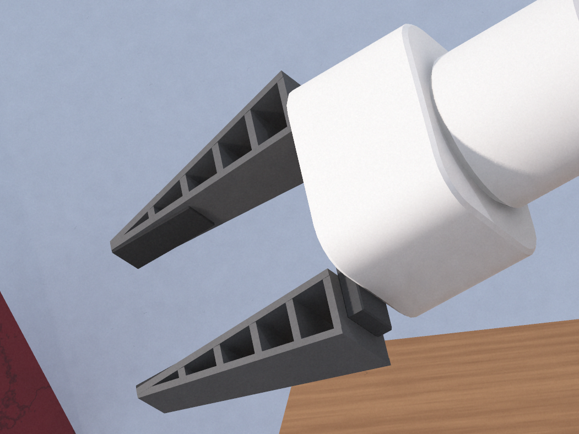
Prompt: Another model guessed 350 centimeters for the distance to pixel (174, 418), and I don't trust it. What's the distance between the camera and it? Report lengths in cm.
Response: Roughly 270.6 centimeters from the viewpoint.

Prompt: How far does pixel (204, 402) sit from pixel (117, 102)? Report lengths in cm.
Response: Roughly 230.9 centimeters.

